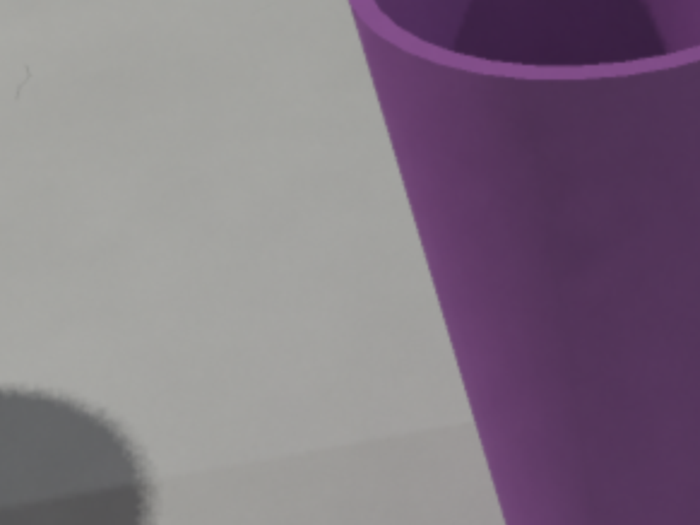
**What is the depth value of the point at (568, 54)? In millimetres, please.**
262 millimeters

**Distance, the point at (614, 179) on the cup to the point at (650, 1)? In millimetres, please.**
61 millimeters

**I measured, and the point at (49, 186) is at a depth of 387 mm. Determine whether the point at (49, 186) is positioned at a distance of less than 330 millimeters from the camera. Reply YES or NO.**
NO

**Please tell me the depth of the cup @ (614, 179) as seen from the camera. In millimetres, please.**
204 millimeters

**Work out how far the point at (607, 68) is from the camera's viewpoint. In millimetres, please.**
195 millimeters

